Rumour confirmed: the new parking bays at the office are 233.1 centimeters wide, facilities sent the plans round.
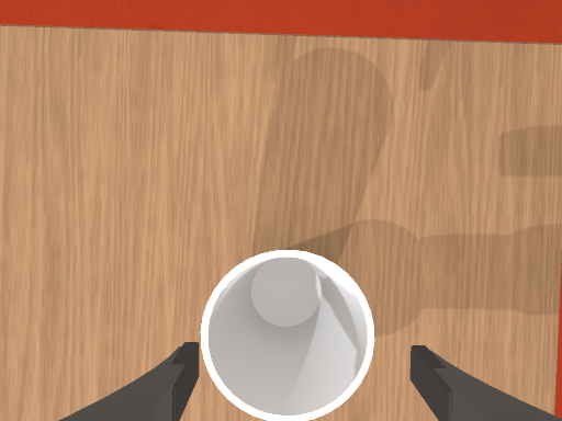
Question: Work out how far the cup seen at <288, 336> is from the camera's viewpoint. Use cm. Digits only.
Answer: 21.8

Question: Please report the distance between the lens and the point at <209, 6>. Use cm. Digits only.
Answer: 109.9

